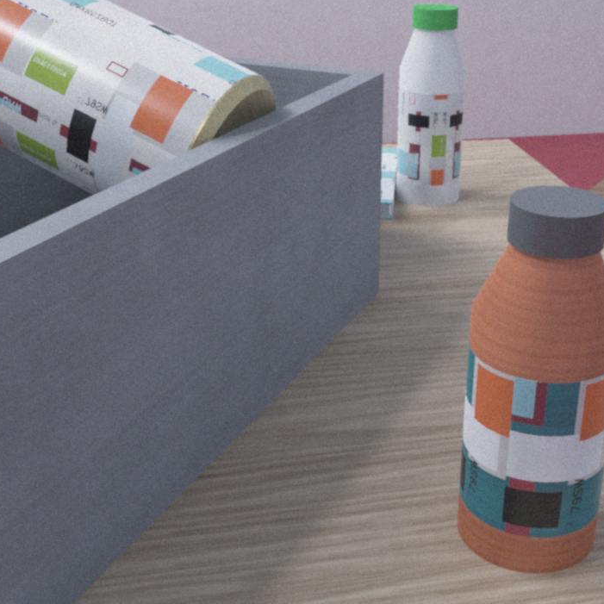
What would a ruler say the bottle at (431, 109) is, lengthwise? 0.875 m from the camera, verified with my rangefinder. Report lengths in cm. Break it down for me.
Depth: about 87.5 cm (your figure)
Edges: (427, 206), (435, 4)
Size in pixels = sqrt((435 - 427)^2 + (206 - 4)^2) = 202 px
Focal length: about 950 px
Physical size = depth * size in pixels / focal length = 87.5 * 202 / 950 = 18.6 cm
